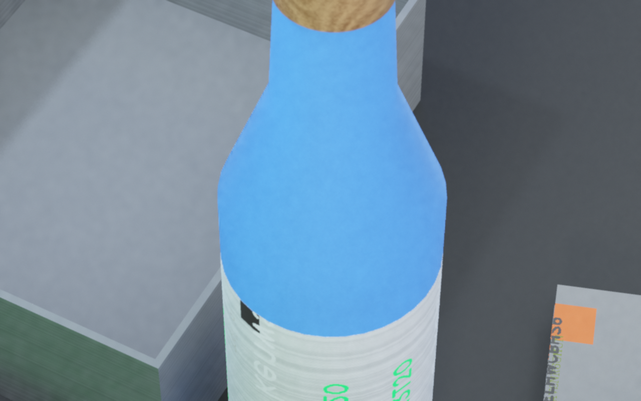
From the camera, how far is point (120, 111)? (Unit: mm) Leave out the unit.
760
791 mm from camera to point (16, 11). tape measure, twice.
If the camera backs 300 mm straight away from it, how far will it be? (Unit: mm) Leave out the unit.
1091
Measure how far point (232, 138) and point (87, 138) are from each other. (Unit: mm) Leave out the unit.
50
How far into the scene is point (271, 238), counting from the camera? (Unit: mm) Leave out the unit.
542
